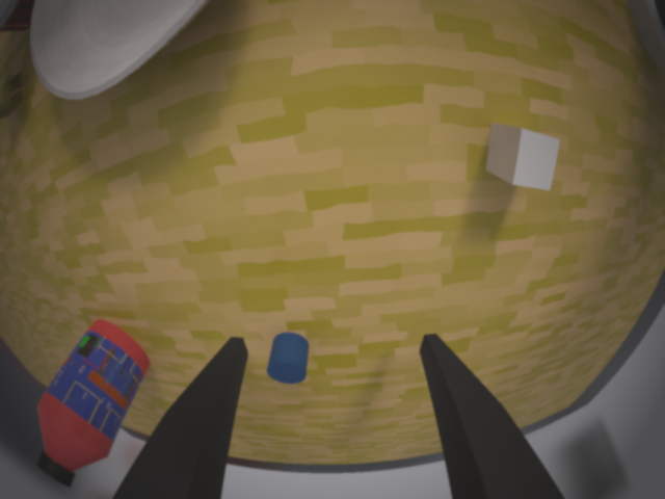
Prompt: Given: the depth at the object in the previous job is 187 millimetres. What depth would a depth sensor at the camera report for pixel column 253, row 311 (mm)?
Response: 142 millimetres

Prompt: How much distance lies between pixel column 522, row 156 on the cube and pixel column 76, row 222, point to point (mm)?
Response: 241 millimetres

